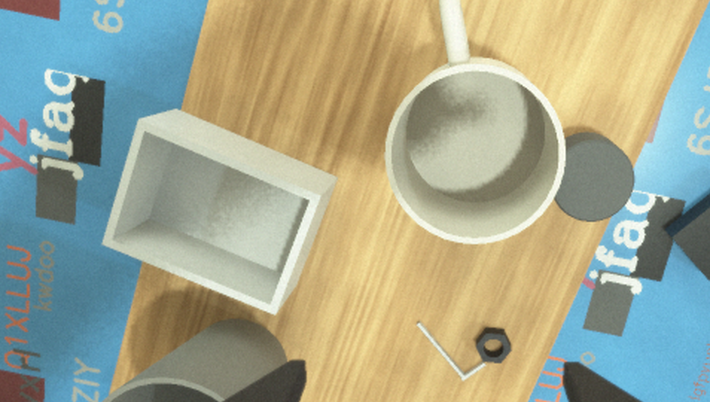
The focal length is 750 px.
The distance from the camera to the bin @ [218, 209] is 460 millimetres.
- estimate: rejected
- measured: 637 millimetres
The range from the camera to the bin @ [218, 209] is 637 millimetres.
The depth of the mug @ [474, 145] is 589 millimetres.
